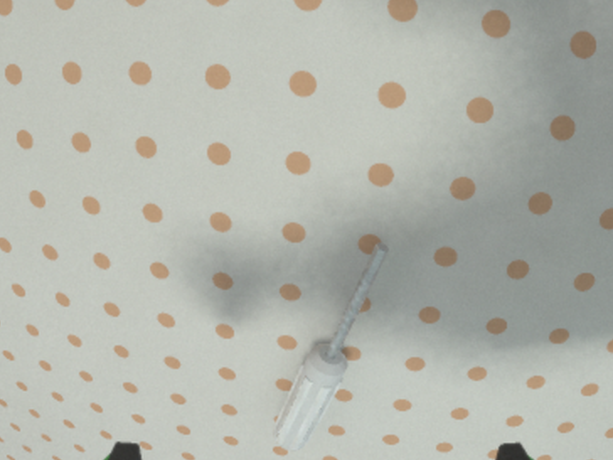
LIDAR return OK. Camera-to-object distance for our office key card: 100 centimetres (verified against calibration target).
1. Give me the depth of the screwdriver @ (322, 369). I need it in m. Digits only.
0.19
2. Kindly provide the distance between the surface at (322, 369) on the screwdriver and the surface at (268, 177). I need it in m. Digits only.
0.074
